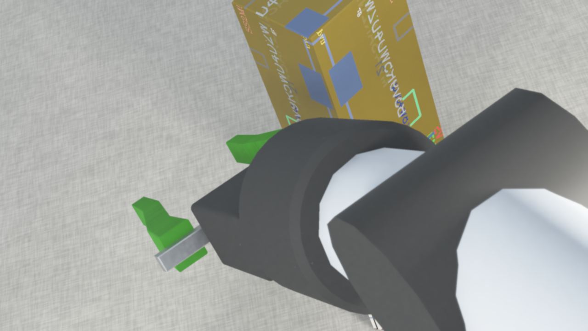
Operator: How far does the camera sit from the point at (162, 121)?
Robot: roughly 967 millimeters
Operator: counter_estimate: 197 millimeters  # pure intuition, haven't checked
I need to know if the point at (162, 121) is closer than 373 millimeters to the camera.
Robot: no
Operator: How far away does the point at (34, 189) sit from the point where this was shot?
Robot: roughly 954 millimeters
